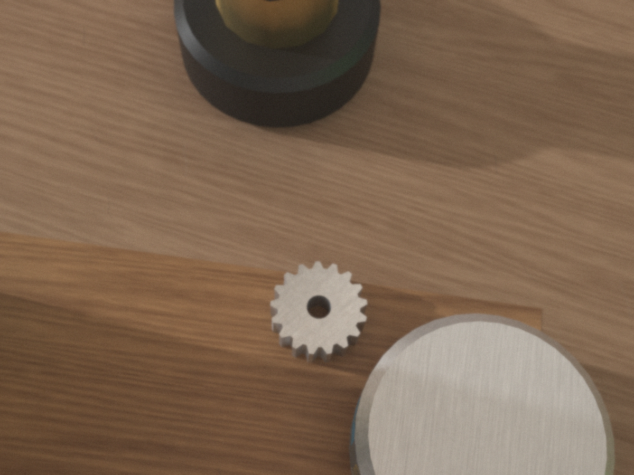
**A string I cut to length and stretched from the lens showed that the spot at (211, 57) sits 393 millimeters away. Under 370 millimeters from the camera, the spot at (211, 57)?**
No

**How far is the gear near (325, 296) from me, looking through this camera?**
379 millimeters

